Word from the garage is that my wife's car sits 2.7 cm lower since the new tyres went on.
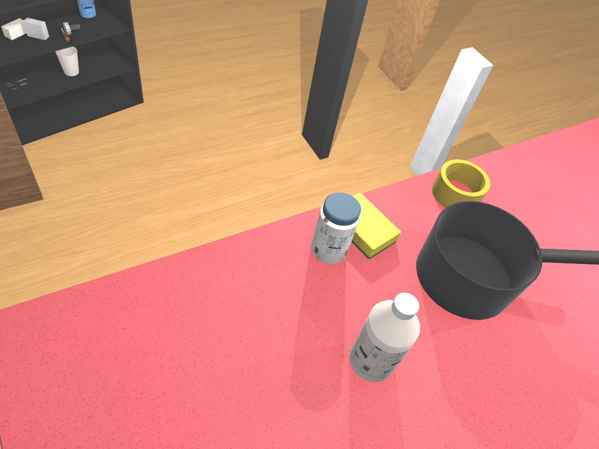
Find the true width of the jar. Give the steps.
Depth: about 74.4 cm
Opposite edges: (317, 222), (353, 234)
Size in pixels = sqrt((353 - 317)^2 + (234 - 222)^2) = 38 px
Focal length: about 490 px
Real size = depth * size in pixels / focal length = 74.4 * 38 / 490 = 5.8 cm
